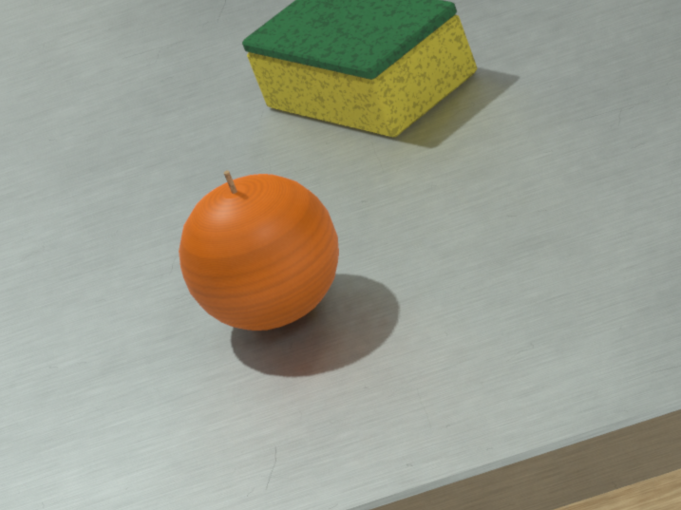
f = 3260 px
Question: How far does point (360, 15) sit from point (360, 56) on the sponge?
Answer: Between point (360, 56) on the sponge and point (360, 15), the distance is 0.04 m.

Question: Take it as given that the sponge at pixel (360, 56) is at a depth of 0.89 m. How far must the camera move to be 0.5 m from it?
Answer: That would be 0.39 m.

